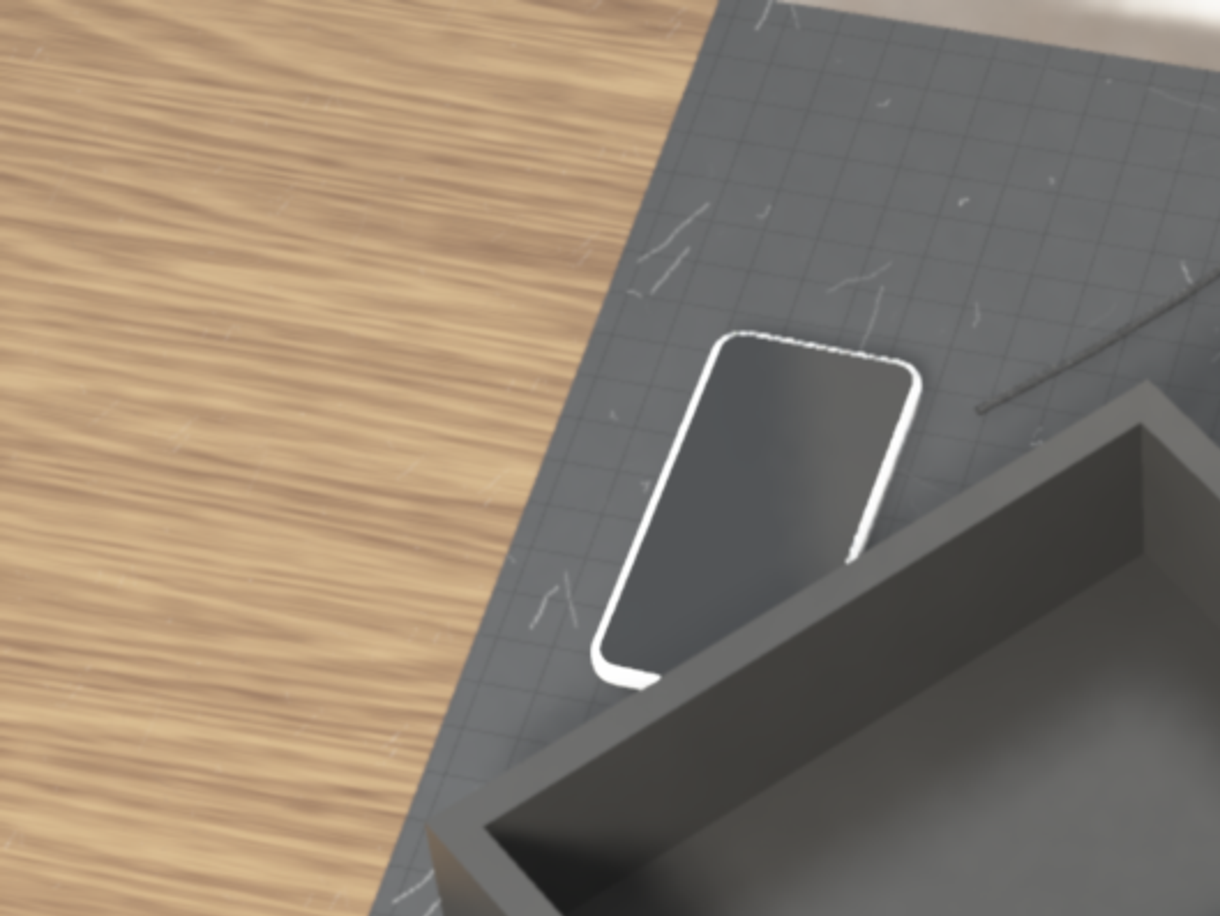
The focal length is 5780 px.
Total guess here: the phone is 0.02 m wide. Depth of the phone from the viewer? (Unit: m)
2.05 m.
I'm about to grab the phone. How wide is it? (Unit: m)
0.08 m.
